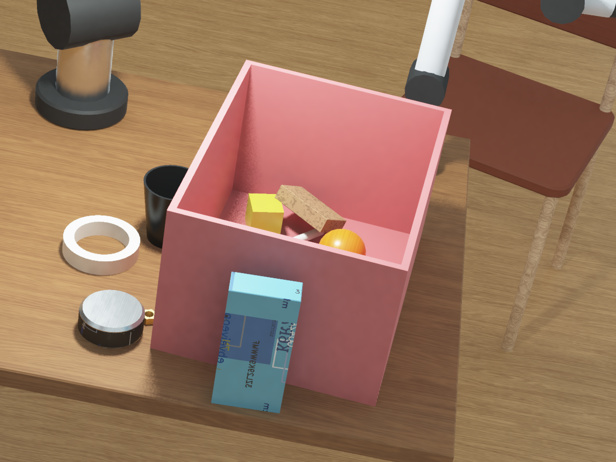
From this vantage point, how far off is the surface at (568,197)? ~4.08 metres
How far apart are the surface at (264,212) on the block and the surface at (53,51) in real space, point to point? ~2.24 metres
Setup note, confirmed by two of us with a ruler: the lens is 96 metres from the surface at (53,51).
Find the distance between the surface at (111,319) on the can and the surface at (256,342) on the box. ~0.22 metres
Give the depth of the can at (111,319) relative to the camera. ~1.97 metres
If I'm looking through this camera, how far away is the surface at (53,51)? 96 metres can't be right. It looks like about 4.28 metres.
